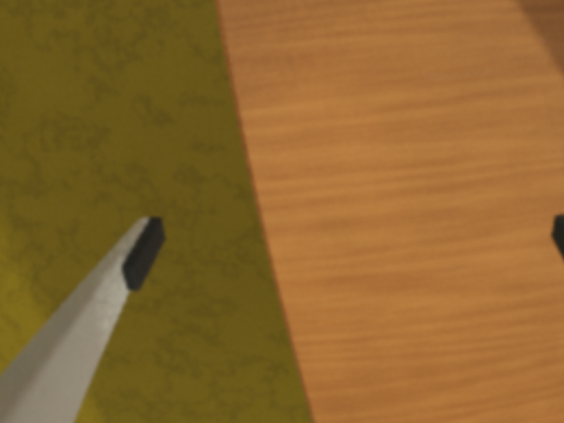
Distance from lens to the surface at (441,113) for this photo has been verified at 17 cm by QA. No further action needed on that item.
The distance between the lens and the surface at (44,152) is 113.3 cm.
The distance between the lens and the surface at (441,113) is 17 cm.
